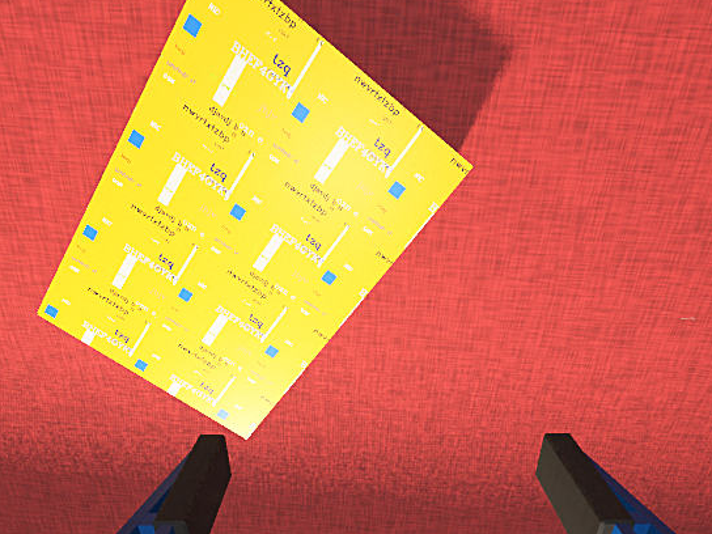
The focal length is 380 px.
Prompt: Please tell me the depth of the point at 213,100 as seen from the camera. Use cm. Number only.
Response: 16.6

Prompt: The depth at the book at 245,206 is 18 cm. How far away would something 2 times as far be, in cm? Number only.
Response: 36

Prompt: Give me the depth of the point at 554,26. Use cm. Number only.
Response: 18.7

